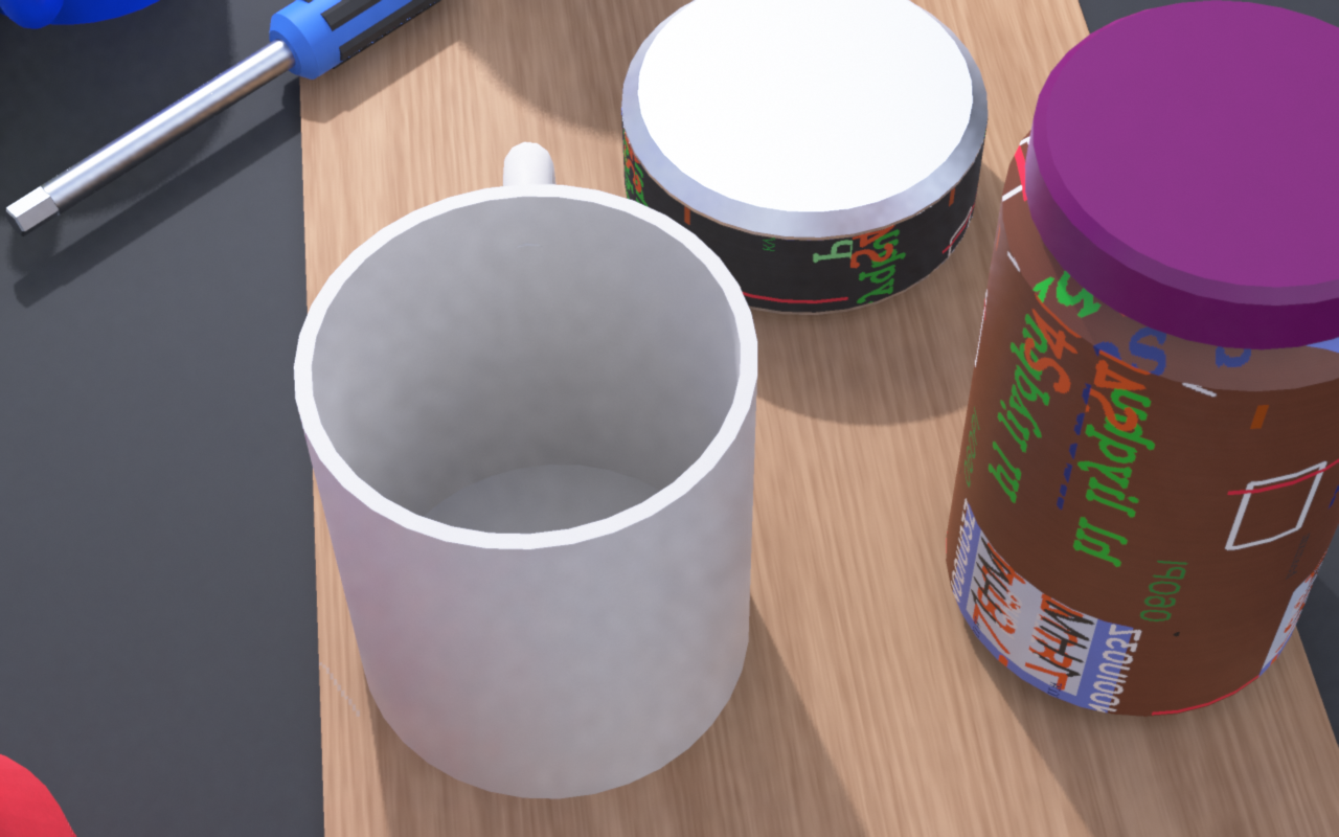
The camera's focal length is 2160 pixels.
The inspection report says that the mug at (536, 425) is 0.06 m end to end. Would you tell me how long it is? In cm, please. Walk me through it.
Real size: about 6.0 cm (as stated)
No estimate is needed, so the answer is 6.0 cm.
